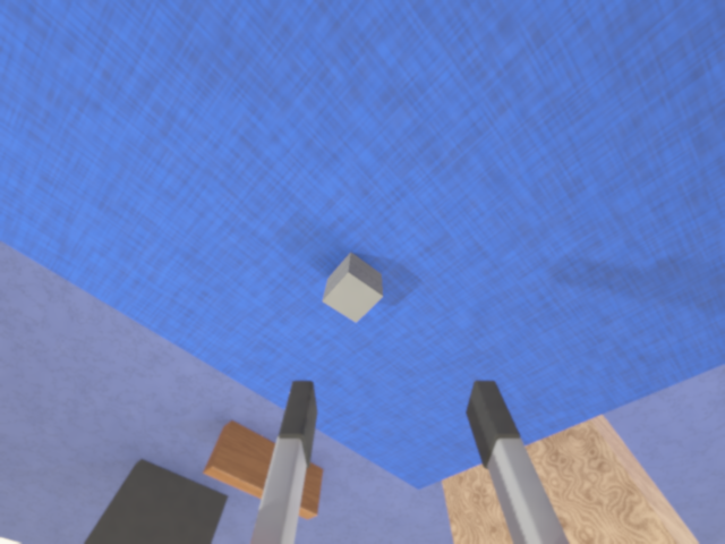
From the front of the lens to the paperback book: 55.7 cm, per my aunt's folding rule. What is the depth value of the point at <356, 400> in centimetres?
35.5 cm
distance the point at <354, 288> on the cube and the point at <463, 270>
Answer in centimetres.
10.3 cm
